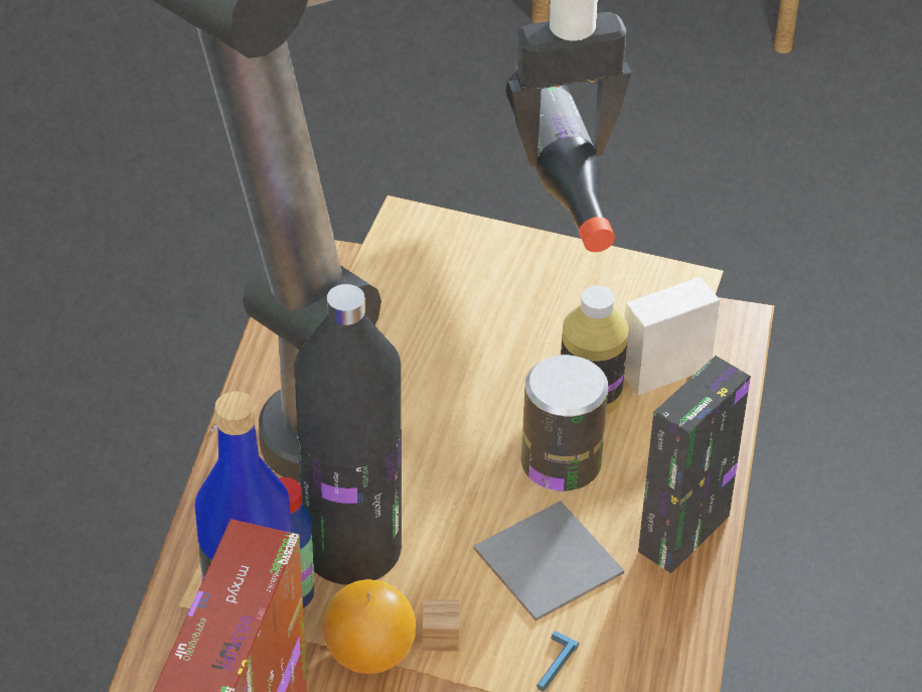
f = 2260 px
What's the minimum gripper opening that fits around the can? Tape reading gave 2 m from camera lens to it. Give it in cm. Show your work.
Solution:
Distance: about 200.0 cm (given)
Edges: (522, 421), (604, 425)
Apparent size = sqrt((604 - 522)^2 + (425 - 421)^2) = 82 px
True size = distance * apparent size / focal length = 200.0 * 82 / 2260 = 7.3 cm
